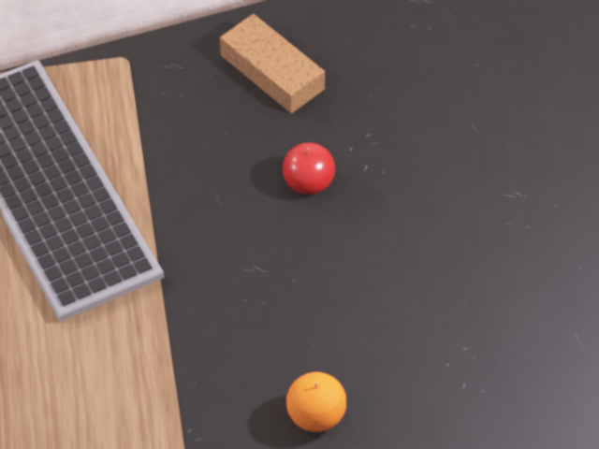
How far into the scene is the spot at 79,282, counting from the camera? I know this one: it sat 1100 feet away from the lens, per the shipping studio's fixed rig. 1100 feet can't be right. It looks like about 8.5 feet.
